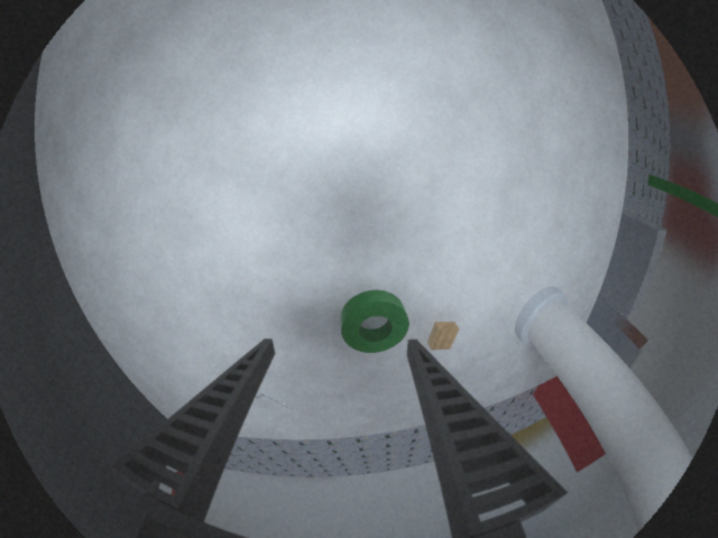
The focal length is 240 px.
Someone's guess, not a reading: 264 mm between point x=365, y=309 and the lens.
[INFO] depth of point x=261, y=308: 219 mm
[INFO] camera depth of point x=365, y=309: 206 mm
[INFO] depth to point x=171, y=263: 187 mm
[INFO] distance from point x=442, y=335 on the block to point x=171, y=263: 292 mm
